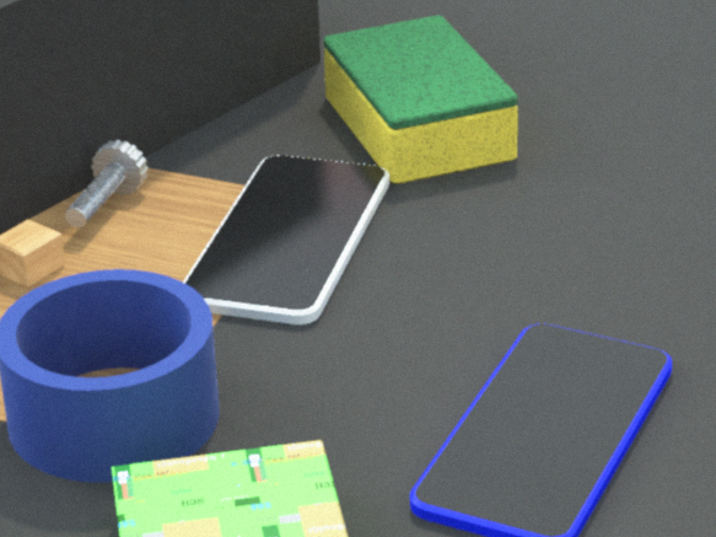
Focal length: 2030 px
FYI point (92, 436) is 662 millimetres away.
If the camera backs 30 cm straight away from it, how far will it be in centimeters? 96.2 cm
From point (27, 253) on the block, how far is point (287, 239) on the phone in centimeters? 10.1 cm
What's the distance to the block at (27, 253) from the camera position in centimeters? 76.8 cm
